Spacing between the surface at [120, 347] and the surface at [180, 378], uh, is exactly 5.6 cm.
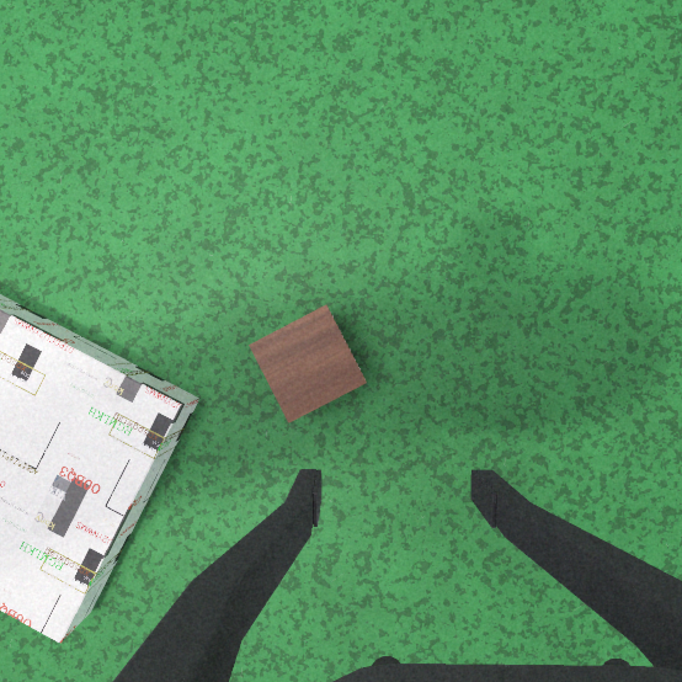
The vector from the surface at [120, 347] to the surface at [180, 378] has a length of 5.6 cm.
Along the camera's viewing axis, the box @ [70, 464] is 25 cm out.
